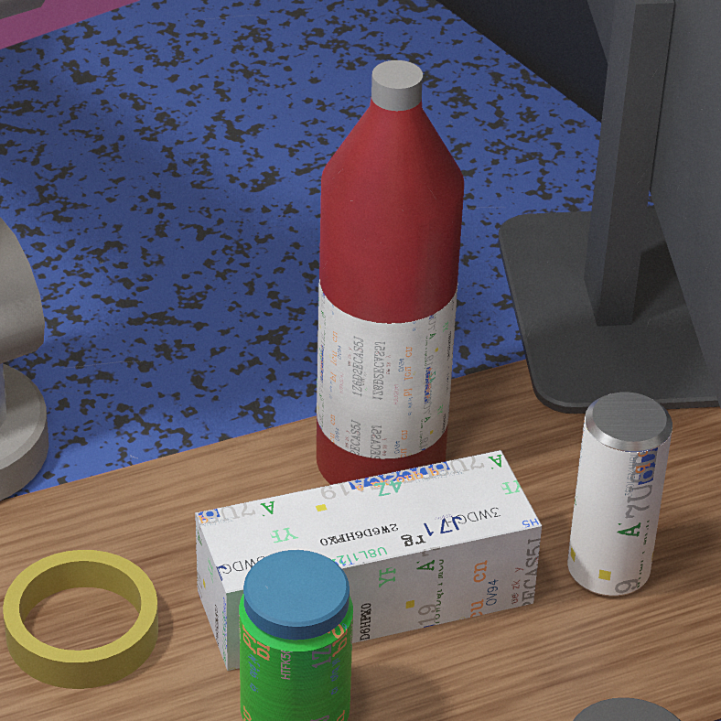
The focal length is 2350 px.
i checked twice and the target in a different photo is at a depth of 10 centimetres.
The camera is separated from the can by 144 centimetres.
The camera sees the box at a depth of 143 centimetres.
